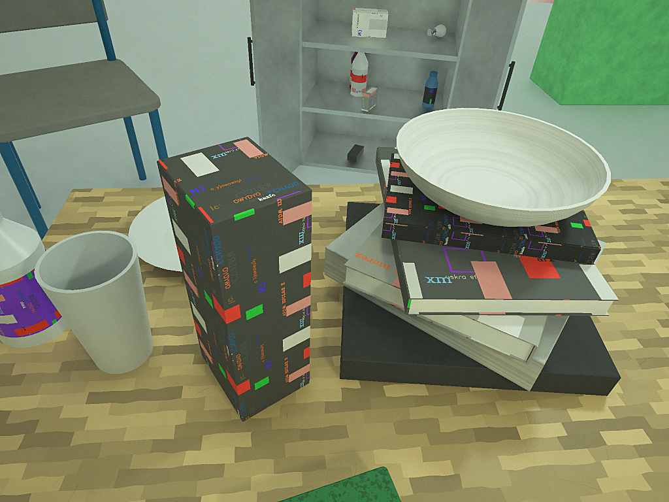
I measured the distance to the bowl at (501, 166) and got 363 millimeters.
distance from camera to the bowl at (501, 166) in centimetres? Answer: 36.3
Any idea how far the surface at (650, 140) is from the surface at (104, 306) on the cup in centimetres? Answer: 215.6
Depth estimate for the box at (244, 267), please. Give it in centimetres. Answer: 22.4
